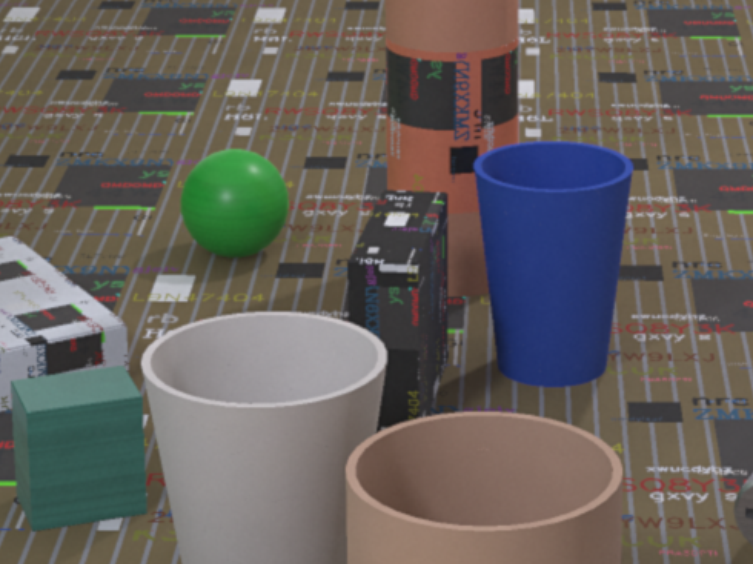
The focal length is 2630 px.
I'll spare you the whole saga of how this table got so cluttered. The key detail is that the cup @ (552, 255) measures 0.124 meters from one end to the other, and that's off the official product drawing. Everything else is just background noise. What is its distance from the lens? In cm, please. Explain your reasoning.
True size ≈ 12.4 cm (from the question)
Edge pixels: (553, 142), (553, 386)
Size in pixels = 386 - 142 = 244 px
Distance = focal length * true size / size in pixels = 2630 * 12.4 / 244 = 133.7 cm
